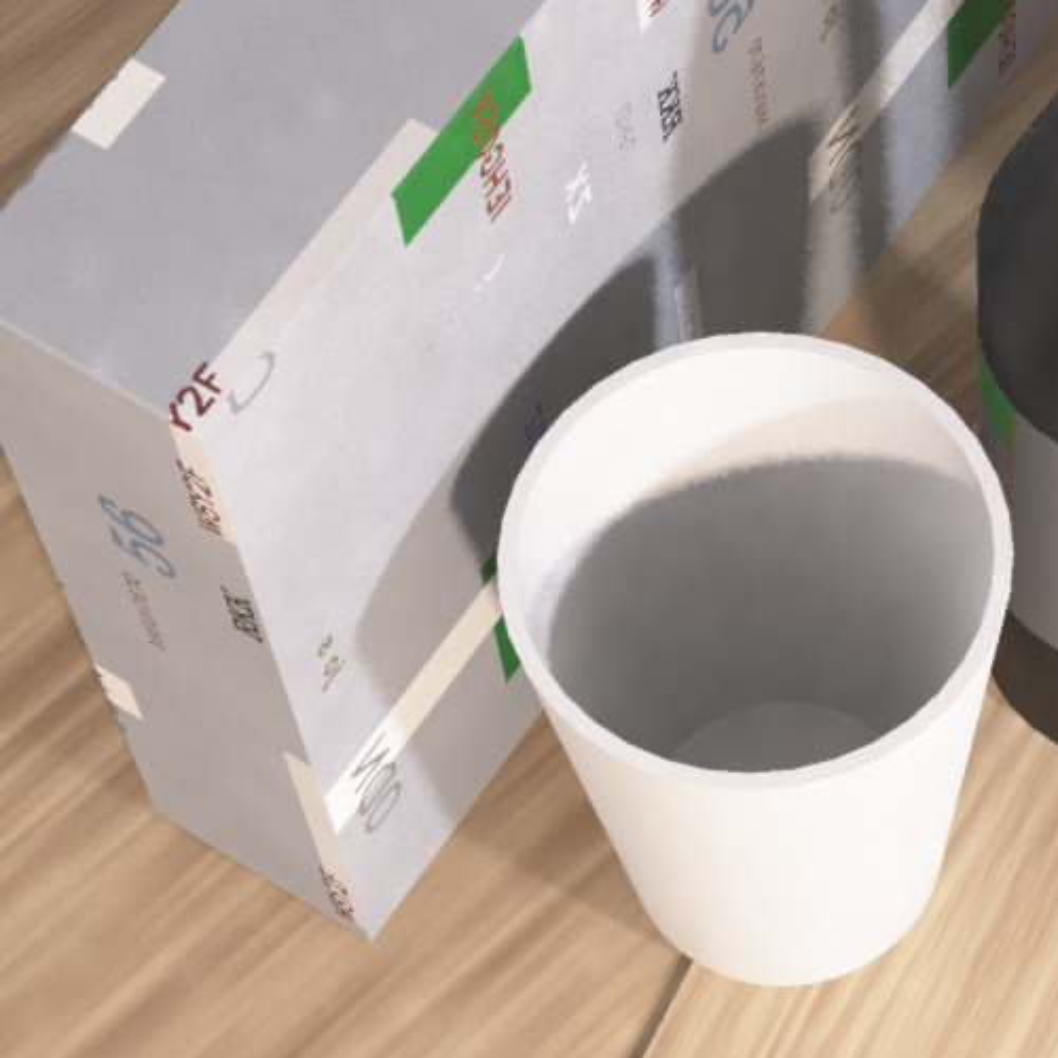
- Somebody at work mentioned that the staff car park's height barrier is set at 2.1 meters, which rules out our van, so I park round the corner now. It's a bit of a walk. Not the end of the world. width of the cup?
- 0.081 meters
